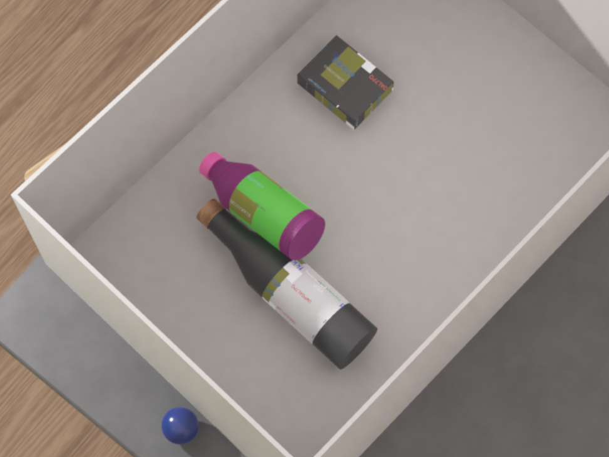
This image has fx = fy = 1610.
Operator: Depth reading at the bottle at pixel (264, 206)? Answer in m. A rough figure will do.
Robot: 1.7 m
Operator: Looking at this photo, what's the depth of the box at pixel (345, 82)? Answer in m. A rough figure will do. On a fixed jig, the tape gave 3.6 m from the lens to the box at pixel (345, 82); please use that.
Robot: 3.6 m
